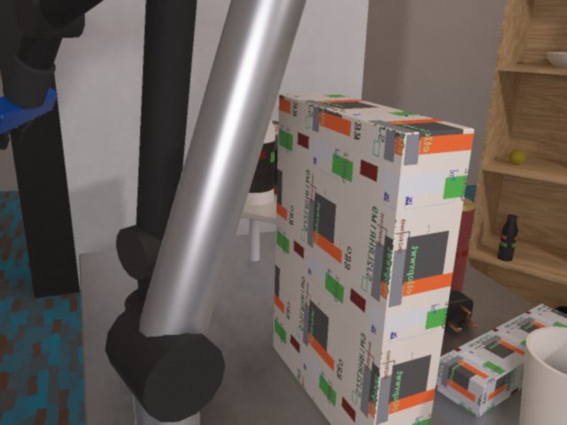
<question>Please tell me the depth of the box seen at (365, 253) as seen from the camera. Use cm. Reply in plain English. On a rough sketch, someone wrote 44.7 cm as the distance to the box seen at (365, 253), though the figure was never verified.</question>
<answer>Seen from the camera, the box seen at (365, 253) lies at a depth of 38.2 cm.</answer>
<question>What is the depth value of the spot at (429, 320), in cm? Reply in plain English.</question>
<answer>The spot at (429, 320) is at a depth of 38.8 cm.</answer>
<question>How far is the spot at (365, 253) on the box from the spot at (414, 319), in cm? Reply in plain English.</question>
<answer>A straight line from the spot at (365, 253) on the box to the spot at (414, 319) would be 5.9 cm long.</answer>
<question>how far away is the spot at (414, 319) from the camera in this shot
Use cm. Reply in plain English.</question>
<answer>The camera sees the spot at (414, 319) at a depth of 38.1 cm.</answer>
